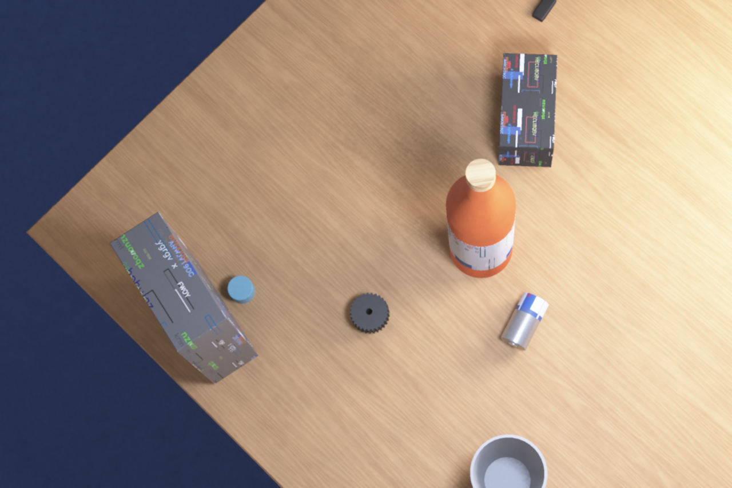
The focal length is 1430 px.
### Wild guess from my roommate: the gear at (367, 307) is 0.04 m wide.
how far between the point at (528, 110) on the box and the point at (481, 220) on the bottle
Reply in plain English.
I'd say 0.23 m.

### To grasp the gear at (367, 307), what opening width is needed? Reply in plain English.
Looks like 0.05 m.

